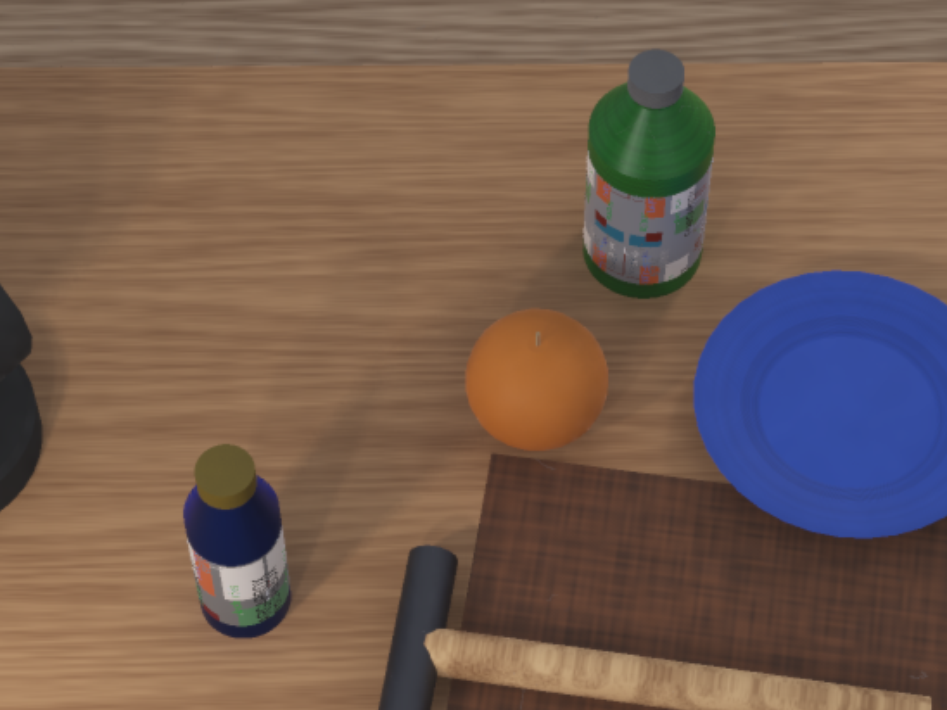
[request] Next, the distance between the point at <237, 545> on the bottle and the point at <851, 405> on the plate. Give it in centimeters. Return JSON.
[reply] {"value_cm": 37}
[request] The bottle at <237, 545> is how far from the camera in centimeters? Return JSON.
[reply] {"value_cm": 138}
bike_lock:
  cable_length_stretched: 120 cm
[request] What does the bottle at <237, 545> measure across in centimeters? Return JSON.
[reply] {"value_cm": 5}
